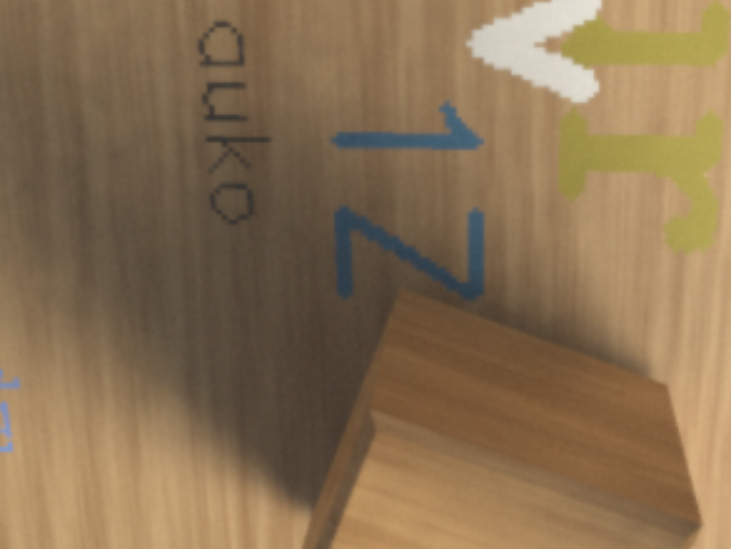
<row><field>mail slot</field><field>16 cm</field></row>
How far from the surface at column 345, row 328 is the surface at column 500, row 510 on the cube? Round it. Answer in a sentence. The vector from the surface at column 500, row 510 on the cube to the surface at column 345, row 328 has a length of 4 cm.
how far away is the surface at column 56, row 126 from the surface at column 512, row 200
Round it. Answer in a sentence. In the real scene, the surface at column 512, row 200 and the surface at column 56, row 126 are separated by 5 cm, point to point.
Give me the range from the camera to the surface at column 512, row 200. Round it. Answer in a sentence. The surface at column 512, row 200 sits 14 cm from the camera.
